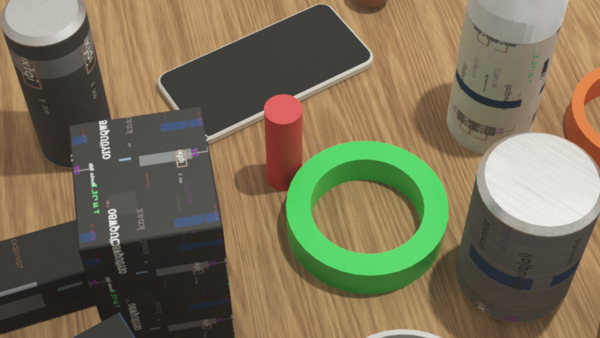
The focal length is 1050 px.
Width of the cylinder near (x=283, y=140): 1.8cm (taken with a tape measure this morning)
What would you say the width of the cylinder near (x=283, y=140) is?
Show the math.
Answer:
Physical span = 1.8 cm (given)
So the width is 1.8 cm.
